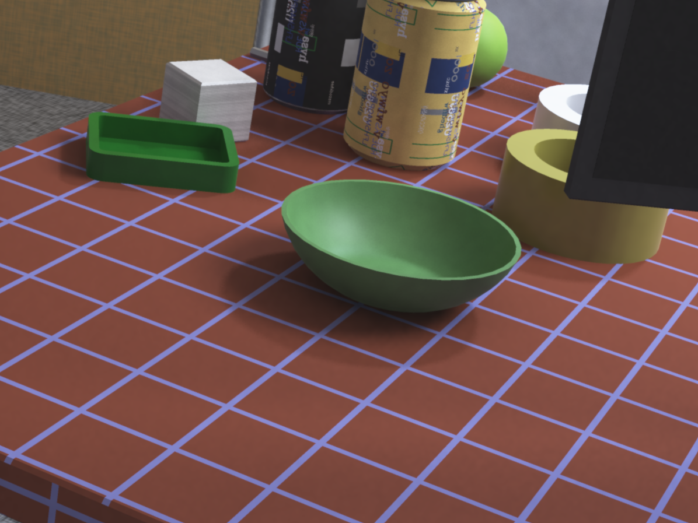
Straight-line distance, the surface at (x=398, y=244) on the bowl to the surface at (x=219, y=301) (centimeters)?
13.9 centimetres.
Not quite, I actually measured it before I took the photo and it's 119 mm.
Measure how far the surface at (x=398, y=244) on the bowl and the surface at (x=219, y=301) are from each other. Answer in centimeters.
11.9 centimetres.
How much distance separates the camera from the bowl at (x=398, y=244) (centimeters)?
83.3 centimetres.
